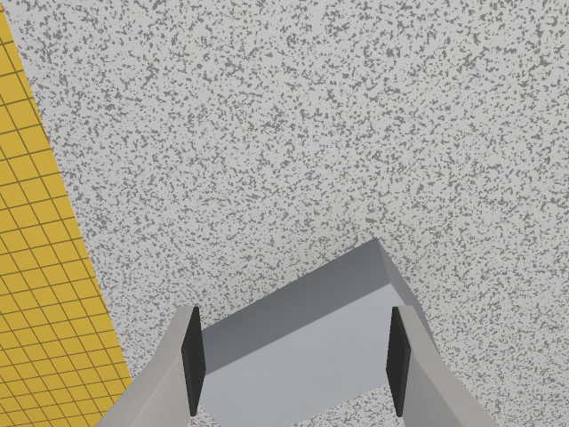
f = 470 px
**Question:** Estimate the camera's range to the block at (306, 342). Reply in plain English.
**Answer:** I'd say 17.6 centimeters.

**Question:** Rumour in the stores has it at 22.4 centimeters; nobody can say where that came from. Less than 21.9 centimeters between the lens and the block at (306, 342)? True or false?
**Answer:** true

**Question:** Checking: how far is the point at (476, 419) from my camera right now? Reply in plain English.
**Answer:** Estimated at 8.9 centimeters.

